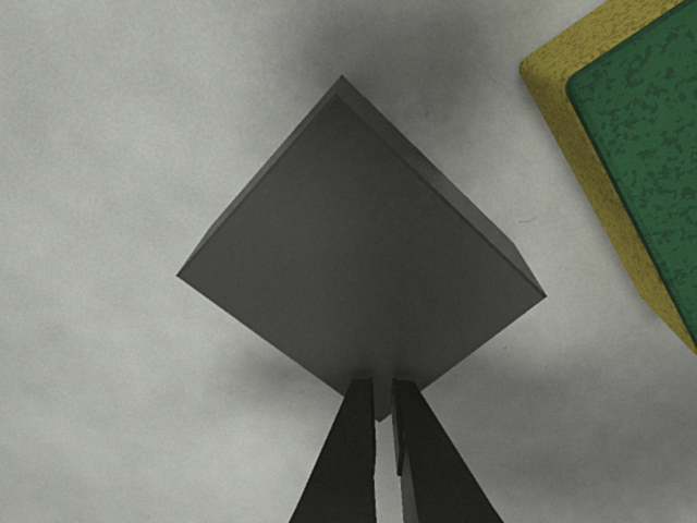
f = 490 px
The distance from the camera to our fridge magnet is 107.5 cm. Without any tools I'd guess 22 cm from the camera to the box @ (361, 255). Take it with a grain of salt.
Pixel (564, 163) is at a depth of 14.3 cm.
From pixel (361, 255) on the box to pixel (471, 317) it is 3.4 cm.
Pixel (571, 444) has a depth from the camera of 19.3 cm.
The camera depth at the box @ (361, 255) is 12.1 cm.
